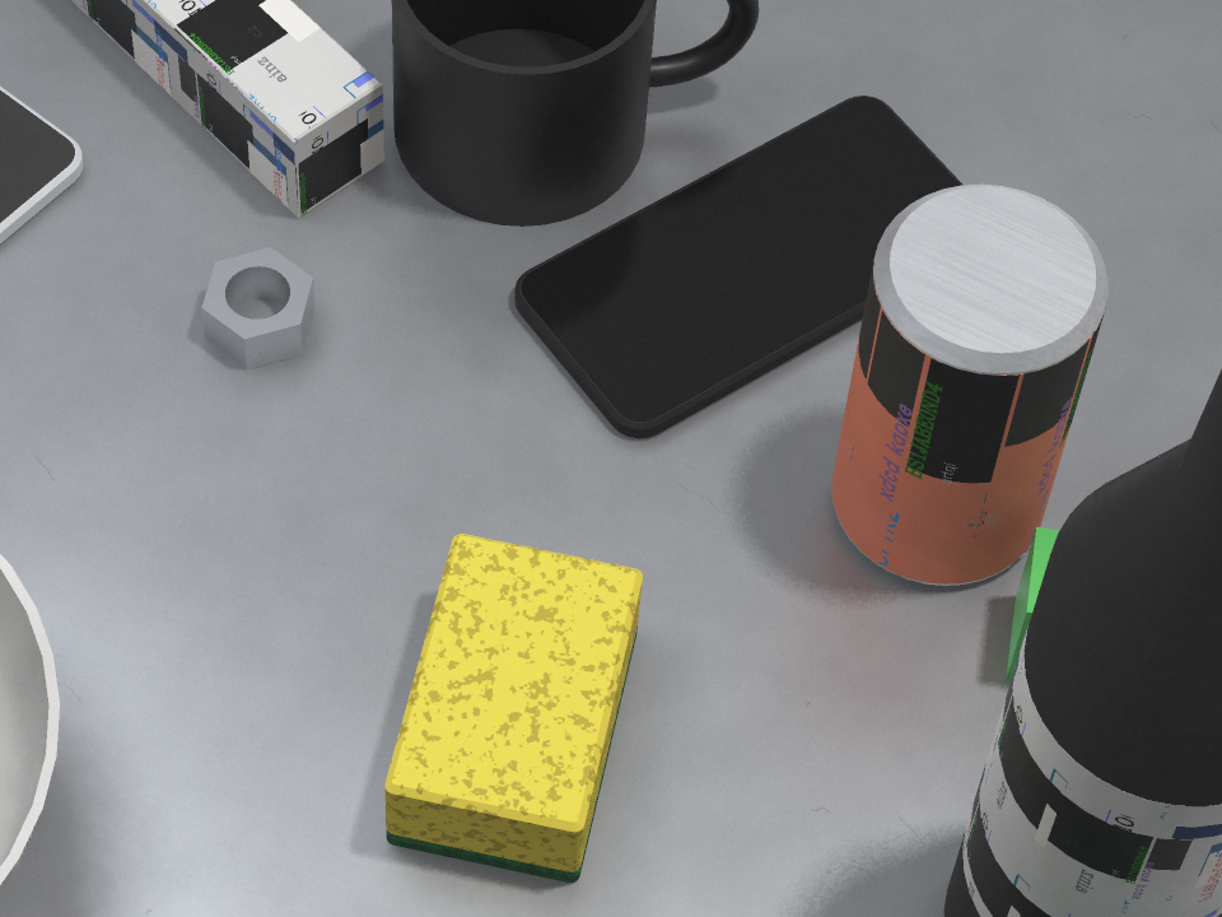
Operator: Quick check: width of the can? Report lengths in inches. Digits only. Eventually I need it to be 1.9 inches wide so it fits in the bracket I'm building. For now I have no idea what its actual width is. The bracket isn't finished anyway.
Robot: 2.5
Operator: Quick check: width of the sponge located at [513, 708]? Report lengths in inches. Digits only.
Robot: 2.3
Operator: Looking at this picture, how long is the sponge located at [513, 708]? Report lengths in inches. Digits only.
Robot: 3.7
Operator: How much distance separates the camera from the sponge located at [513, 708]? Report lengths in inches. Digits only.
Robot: 36.2
